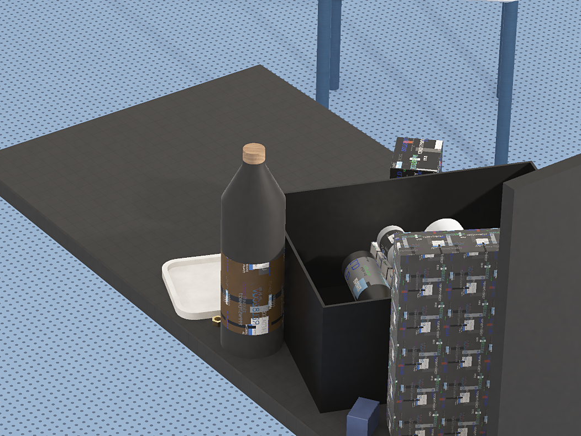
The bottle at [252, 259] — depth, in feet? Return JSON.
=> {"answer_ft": 12.1}
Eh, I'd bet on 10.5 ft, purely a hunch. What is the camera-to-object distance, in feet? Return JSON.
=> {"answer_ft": 12.1}
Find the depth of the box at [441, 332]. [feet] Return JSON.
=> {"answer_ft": 11.6}
